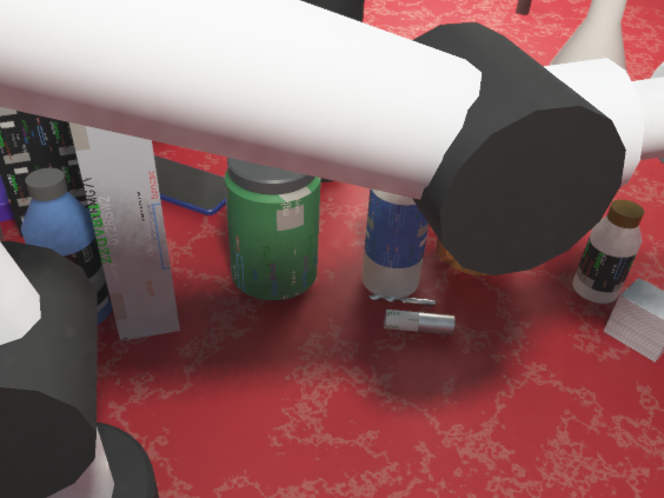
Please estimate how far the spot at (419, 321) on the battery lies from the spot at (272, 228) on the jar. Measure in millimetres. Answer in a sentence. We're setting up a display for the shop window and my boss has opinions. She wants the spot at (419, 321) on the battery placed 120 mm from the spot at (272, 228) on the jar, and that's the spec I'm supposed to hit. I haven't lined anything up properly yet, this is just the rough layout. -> The distance is about 163mm.
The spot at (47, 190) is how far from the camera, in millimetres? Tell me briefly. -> About 520mm.
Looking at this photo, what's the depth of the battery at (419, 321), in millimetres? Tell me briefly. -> 607mm.
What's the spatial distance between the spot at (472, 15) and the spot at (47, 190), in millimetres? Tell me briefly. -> 1048mm
